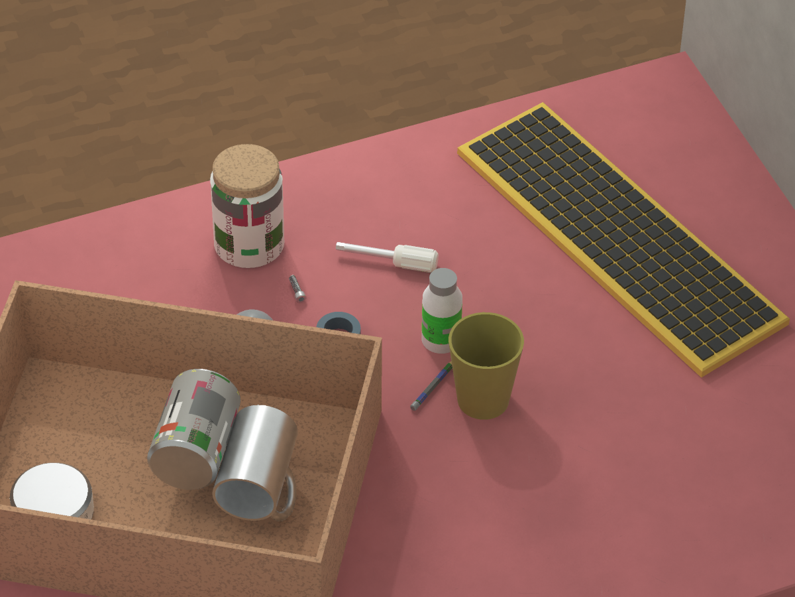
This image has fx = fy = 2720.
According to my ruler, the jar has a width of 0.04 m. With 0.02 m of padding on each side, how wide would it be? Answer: 0.08 m.
